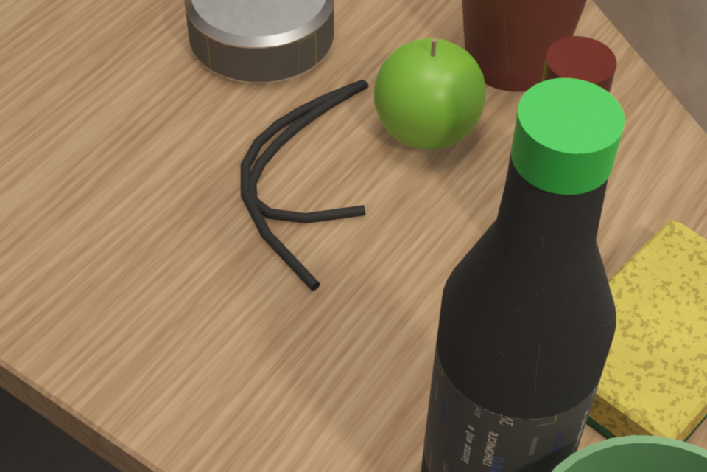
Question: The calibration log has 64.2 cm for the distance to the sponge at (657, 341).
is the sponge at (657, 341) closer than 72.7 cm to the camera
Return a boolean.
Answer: true

